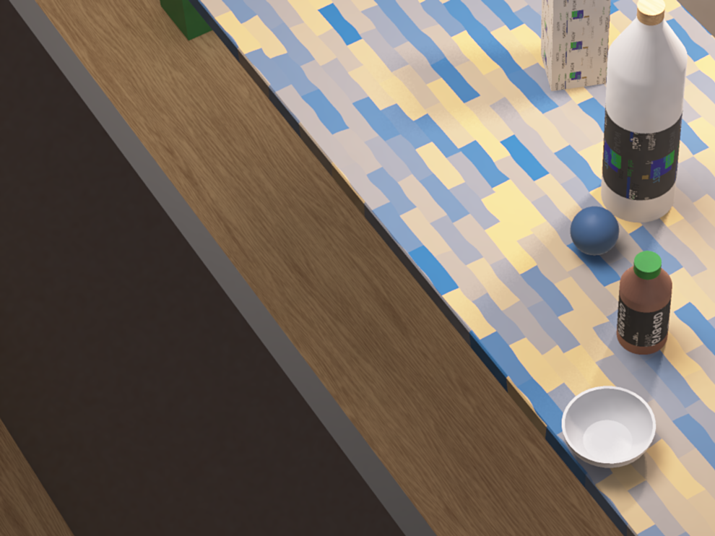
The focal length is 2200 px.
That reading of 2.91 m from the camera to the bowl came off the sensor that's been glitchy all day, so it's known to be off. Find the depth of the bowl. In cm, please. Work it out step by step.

Physical size ≈ 10.1 cm
Endpoints: (562, 426), (655, 426)
Size in pixels = 655 − 562 = 93 px
Distance = focal length × physical size / size in pixels = 2200 × 10.1 / 93 = 238.9 cm
